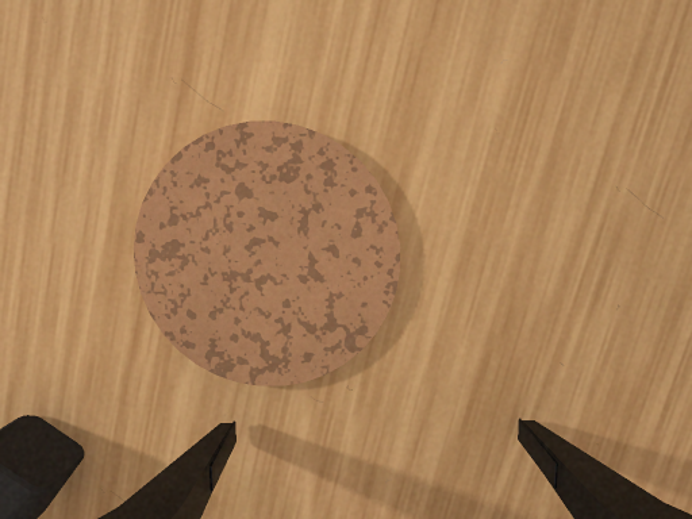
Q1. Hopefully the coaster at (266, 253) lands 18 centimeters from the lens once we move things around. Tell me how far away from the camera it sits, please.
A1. Roughly 13.6 centimeters.

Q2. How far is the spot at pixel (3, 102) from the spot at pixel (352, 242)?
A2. Roughly 12.8 centimeters.

